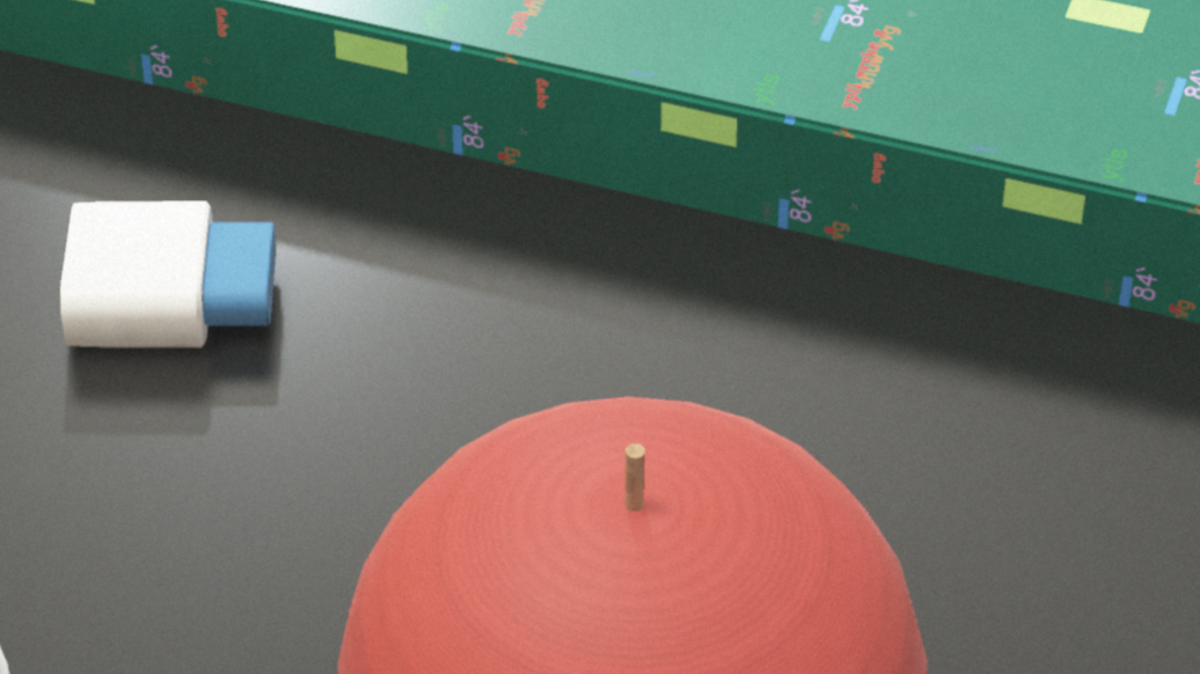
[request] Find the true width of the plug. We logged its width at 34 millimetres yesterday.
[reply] According to the information above, 34 millimetres.
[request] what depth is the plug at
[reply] 568 millimetres from the camera.
